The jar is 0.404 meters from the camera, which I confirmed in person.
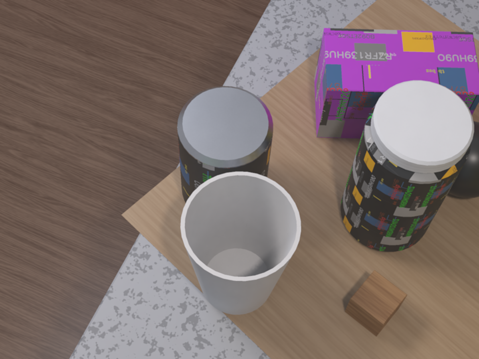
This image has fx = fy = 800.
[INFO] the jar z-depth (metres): 0.404
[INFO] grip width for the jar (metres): 0.055
